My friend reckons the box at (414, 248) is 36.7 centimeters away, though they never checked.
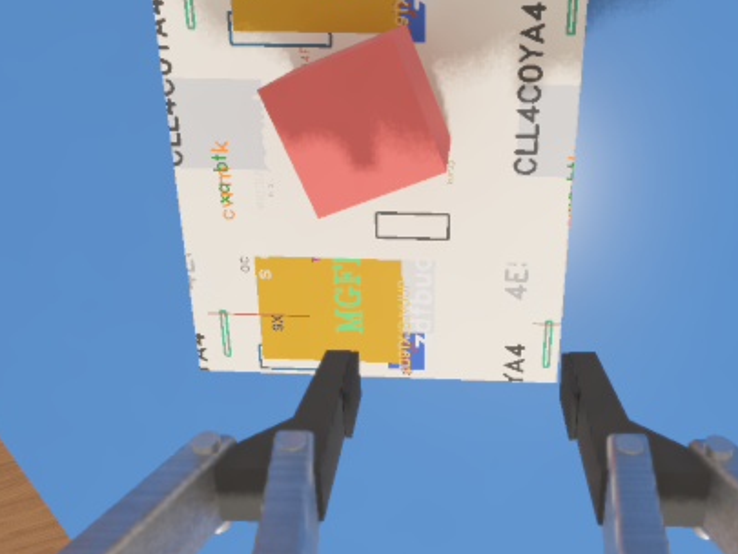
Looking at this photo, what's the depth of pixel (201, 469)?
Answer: About 12 centimeters from the camera.
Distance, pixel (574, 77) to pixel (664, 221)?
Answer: ~9.1 centimeters
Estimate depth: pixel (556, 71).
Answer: 24.2 centimeters, roughly.
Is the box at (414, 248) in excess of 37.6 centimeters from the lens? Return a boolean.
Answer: false
